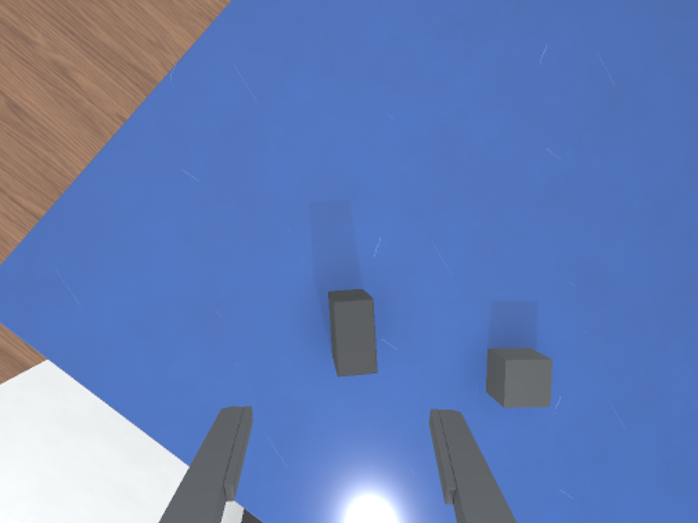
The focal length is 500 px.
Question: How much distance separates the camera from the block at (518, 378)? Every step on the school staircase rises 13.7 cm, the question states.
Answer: approximately 45.2 cm

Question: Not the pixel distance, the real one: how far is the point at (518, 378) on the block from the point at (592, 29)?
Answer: approximately 33.9 cm

